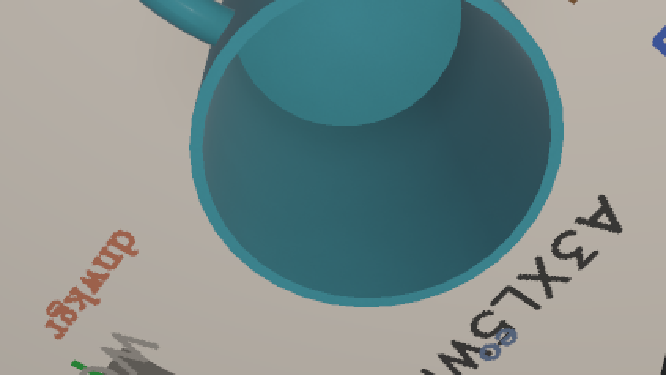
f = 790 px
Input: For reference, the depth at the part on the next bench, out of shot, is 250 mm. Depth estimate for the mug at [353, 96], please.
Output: Roughly 293 mm.
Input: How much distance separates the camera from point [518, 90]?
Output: I'd estimate 210 mm.
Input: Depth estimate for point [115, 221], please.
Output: 317 mm or so.
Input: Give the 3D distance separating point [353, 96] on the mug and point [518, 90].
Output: It's about 93 mm.
